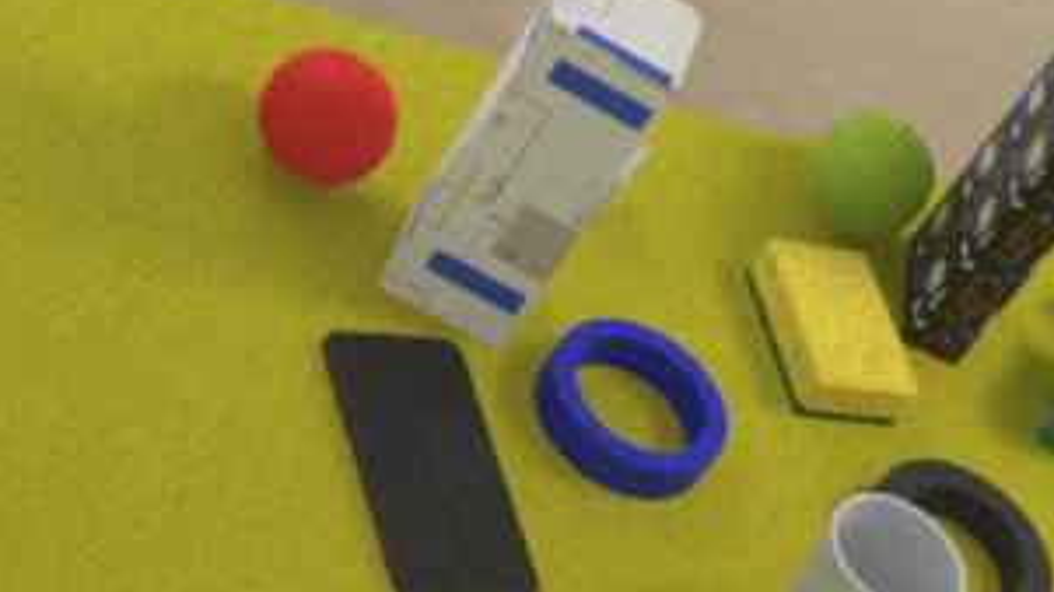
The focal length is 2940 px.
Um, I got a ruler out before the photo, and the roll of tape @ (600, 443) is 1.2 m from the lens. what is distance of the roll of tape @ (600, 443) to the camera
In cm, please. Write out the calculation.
Distance = 120.0 cm (as stated)
Answer: 120.0 cm
